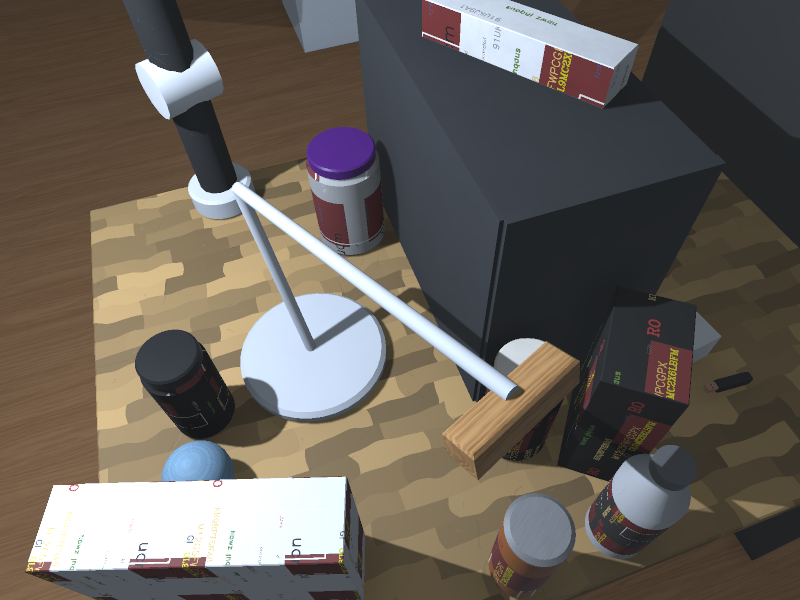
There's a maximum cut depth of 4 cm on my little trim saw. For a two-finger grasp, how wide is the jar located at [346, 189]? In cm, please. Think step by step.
Depth ≈ 69.4 cm
Endpoints: (313, 197), (380, 184)
Size in pixels = √((380 - 313)² + (197 - 184)²) = 68 px
Focal length ≈ 580 px
Physical size = depth · size in pixels / focal length = 69.4 · 68 / 580 = 8.1 cm
